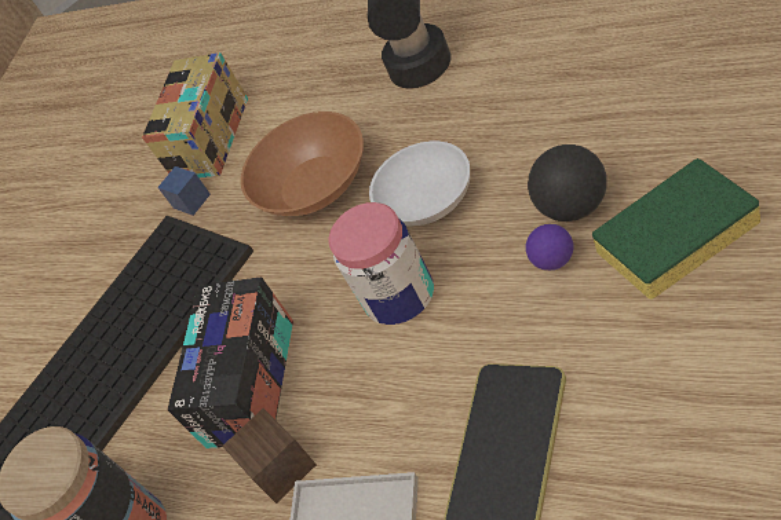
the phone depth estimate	30 in
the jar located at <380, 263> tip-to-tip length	4 in
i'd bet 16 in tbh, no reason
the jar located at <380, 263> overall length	4 in
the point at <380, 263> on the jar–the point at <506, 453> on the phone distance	7 in
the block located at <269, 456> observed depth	32 in
